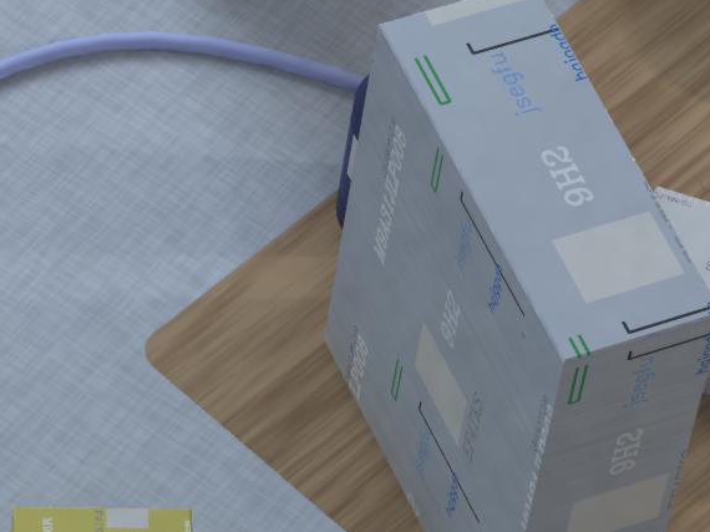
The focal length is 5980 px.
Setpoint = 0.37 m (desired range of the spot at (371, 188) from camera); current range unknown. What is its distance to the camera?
2.24 m from the camera.
